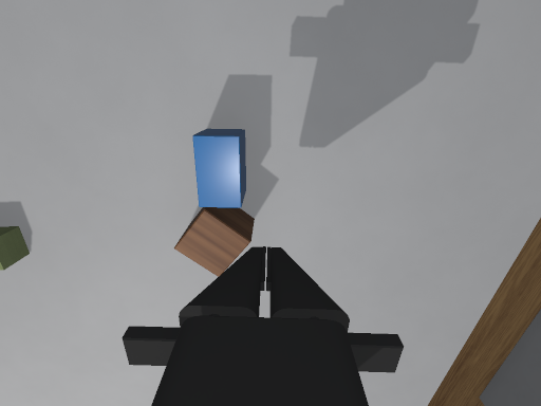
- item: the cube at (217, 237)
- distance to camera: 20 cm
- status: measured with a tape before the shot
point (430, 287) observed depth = 26.8 cm.
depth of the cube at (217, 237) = 20 cm.
